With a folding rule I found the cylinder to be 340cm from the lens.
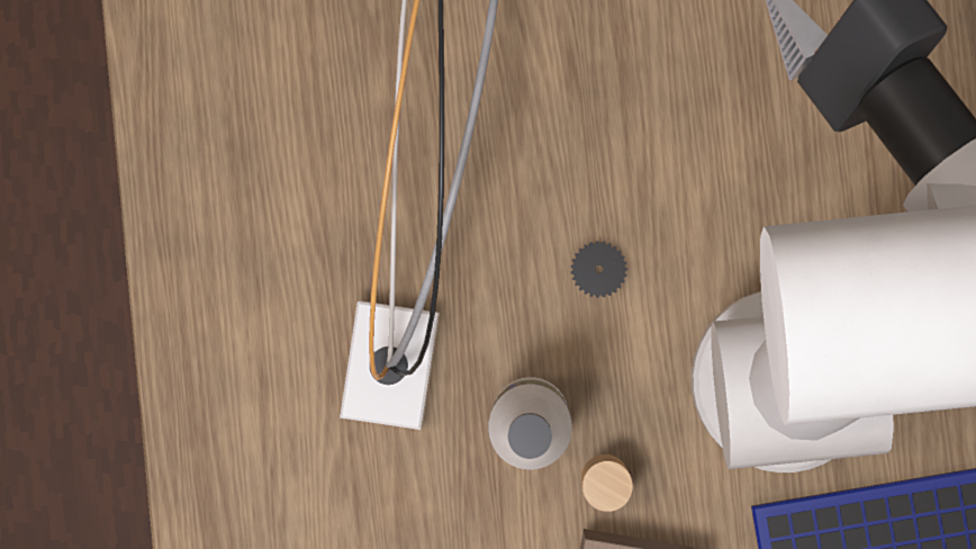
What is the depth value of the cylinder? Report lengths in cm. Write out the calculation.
Depth ≈ 340.0 cm, as given
Answer: 340.0 cm
